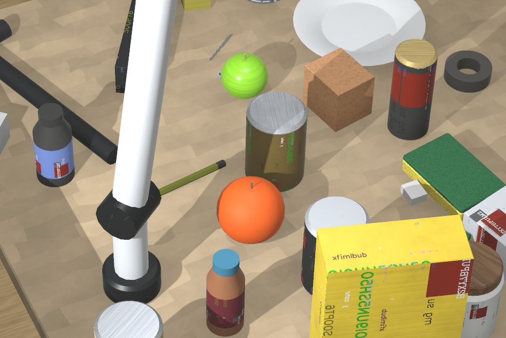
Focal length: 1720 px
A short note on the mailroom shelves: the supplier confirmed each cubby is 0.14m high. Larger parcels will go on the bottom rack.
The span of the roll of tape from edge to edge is 0.06m.
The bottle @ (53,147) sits 2.09m from the camera.
